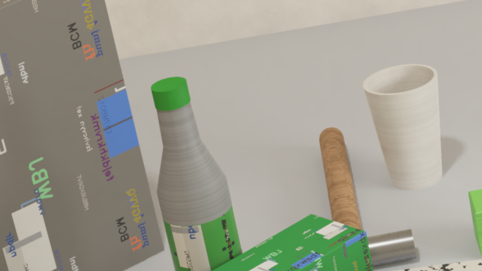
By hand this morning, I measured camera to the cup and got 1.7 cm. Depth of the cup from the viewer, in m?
Roughly 1.72 m. The 1.7 cm figure must have the wrong number or unit.
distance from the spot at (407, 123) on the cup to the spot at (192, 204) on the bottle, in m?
0.3 m
